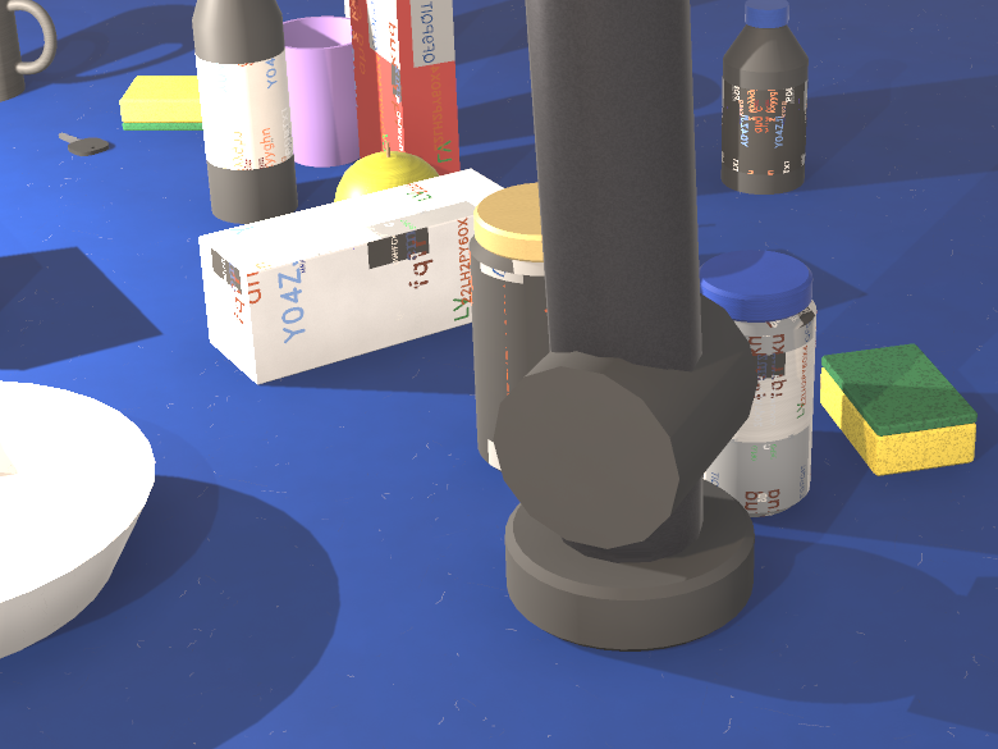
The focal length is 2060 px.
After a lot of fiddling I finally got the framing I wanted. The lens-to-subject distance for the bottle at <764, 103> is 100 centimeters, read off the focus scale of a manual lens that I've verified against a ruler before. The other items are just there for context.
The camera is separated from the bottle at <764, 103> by 100 centimeters.
